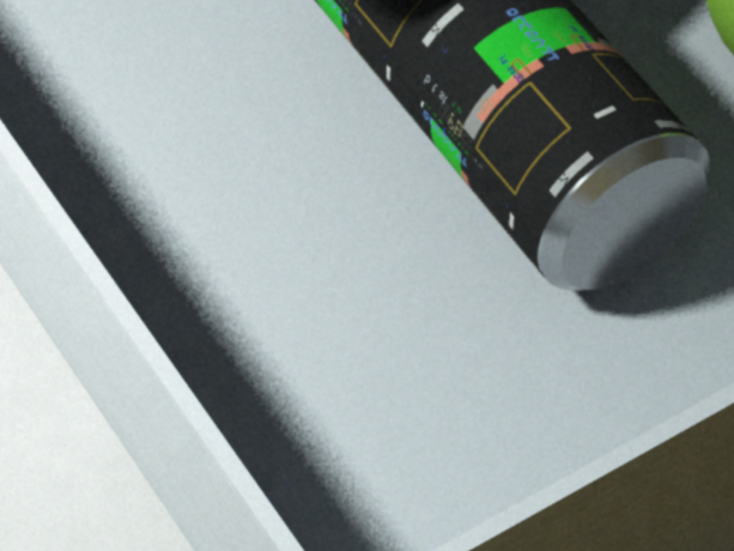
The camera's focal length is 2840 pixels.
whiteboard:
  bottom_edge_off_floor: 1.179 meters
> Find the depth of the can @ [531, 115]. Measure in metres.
0.723 meters or so.
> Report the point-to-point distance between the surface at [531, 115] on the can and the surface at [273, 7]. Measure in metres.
approx 0.122 meters
